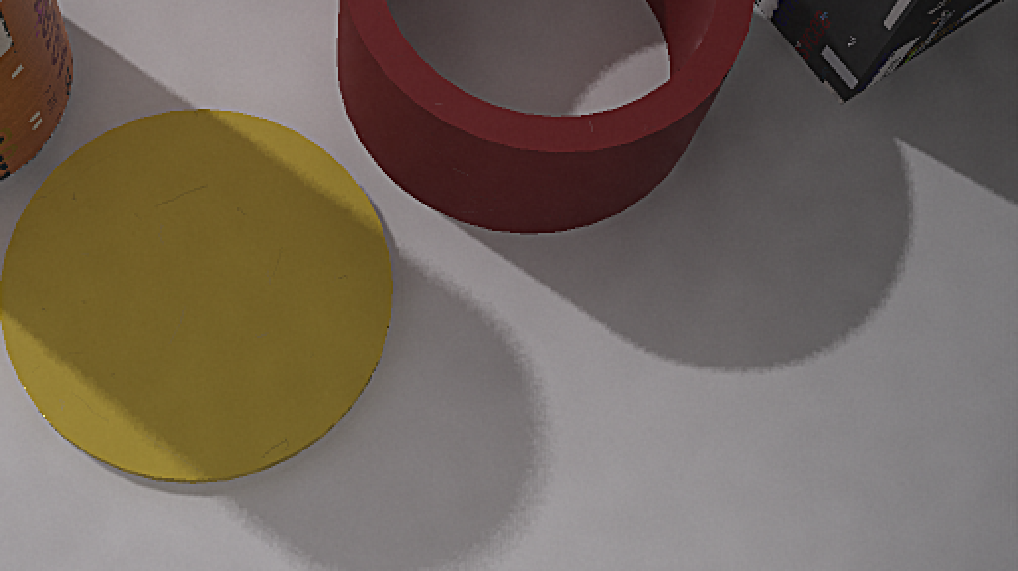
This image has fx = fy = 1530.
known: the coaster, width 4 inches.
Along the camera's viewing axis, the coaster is 15.7 inches out.
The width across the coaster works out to 4 inches.
